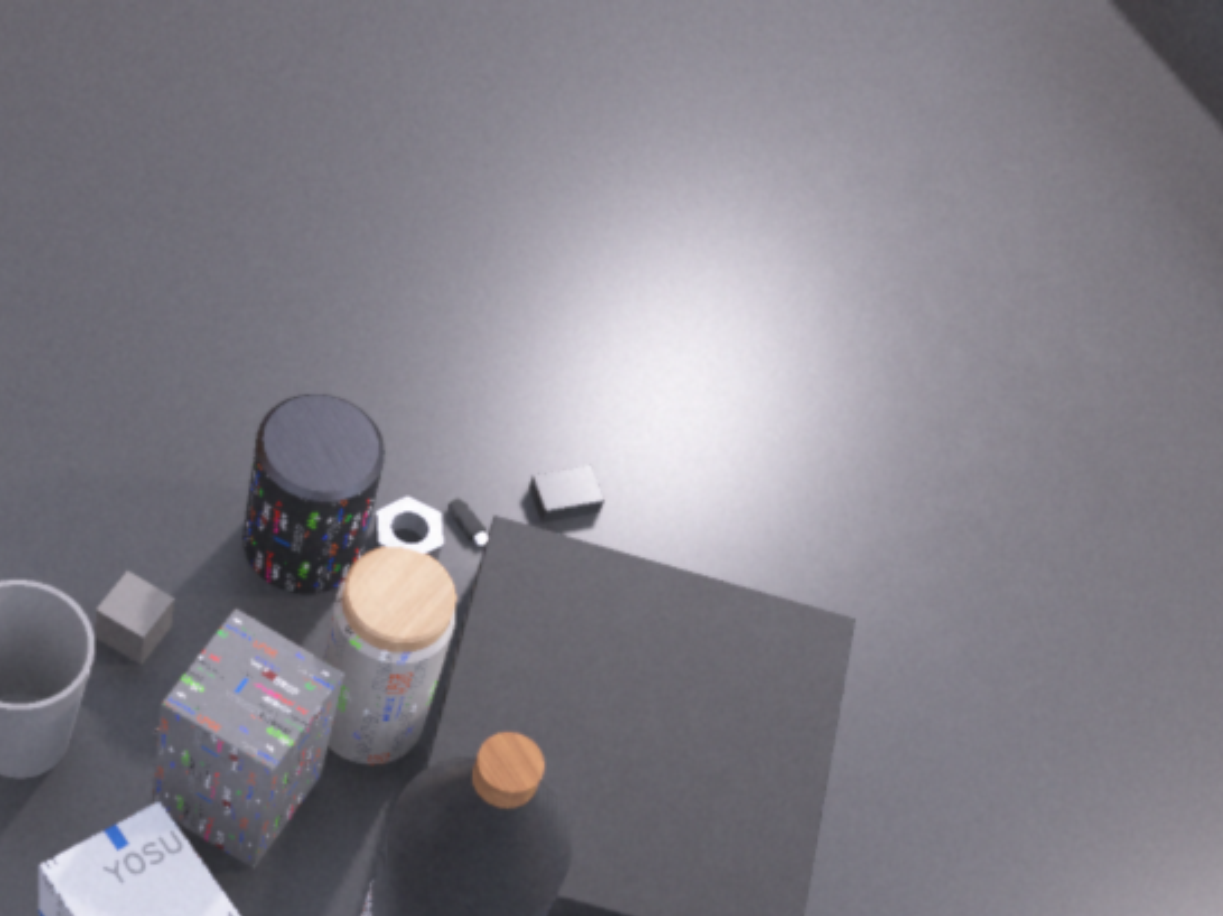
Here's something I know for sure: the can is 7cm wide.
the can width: 7cm
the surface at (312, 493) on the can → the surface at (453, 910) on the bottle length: 33cm
